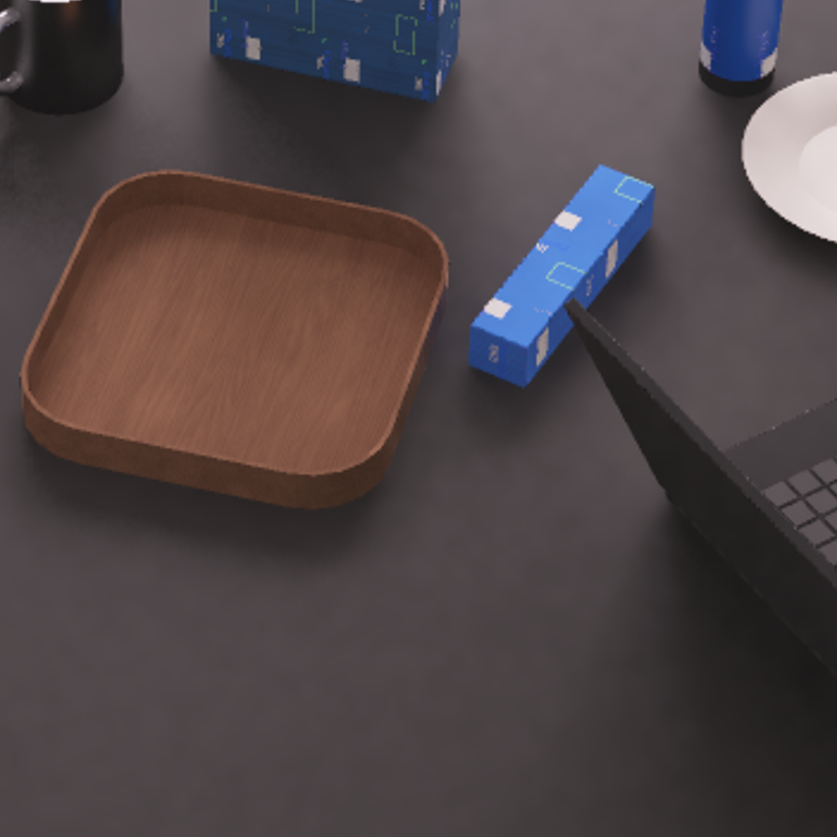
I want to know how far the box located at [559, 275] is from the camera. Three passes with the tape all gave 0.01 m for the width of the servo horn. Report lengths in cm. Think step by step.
Real size ≈ 5.1 cm
Edges: (529, 250), (591, 299)
Size in the image = √((591 - 529)² + (299 - 250)²) = 79 px
Focal length ≈ 4080 px
Distance = focal length · real size / size in the image = 4080 · 5.1 / 79 = 263.4 cm
